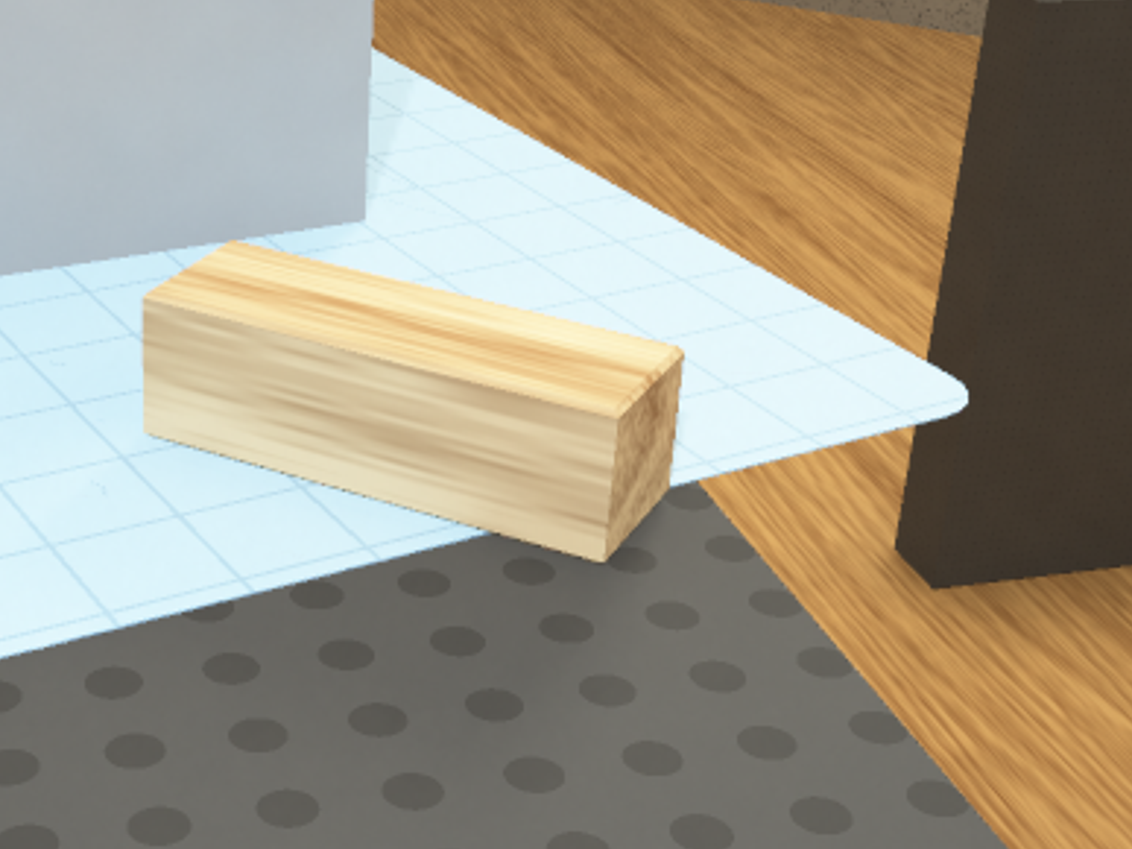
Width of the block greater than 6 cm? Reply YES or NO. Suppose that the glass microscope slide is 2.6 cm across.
NO
